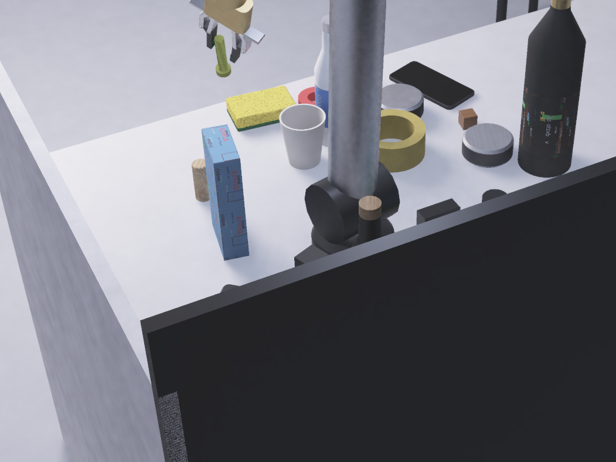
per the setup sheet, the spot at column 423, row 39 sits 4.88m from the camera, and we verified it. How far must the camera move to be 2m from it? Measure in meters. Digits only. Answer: 2.88
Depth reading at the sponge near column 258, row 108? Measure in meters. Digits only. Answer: 2.86
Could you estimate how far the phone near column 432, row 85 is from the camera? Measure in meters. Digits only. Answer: 2.95
